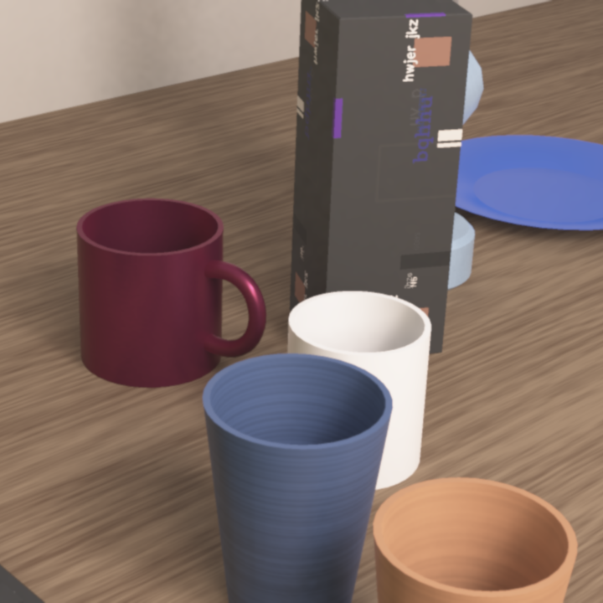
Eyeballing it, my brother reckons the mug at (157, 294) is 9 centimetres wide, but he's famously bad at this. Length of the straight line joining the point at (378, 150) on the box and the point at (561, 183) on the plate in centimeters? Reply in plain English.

The point at (378, 150) on the box and the point at (561, 183) on the plate are 35.4 centimetres apart.

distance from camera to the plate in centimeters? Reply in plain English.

The plate sits 108.6 centimetres from the camera.

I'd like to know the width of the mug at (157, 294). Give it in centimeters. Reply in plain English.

The true width of the mug at (157, 294) is 10.3 centimetres.

